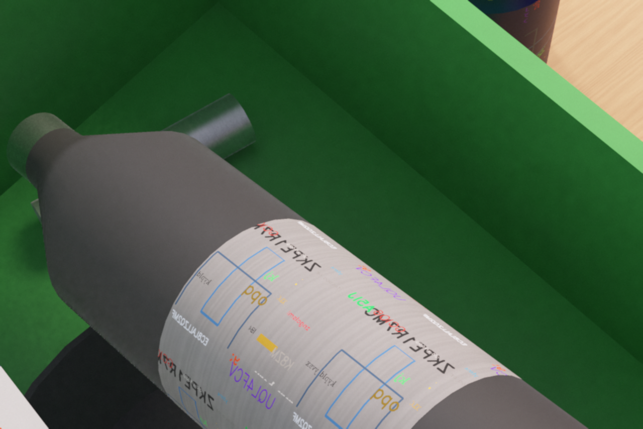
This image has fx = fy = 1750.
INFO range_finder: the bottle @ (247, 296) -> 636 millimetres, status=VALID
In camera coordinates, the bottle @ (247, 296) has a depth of 636 millimetres.
